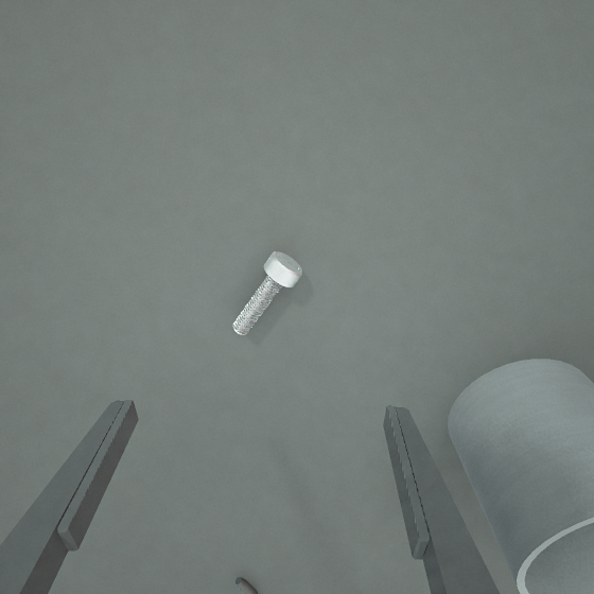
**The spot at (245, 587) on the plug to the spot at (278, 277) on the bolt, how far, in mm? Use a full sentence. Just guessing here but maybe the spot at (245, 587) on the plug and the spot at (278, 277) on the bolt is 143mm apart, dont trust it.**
The direct distance between the spot at (245, 587) on the plug and the spot at (278, 277) on the bolt works out to 264mm.

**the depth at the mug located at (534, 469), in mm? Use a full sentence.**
The distance between the lens and the mug located at (534, 469) is 154mm.

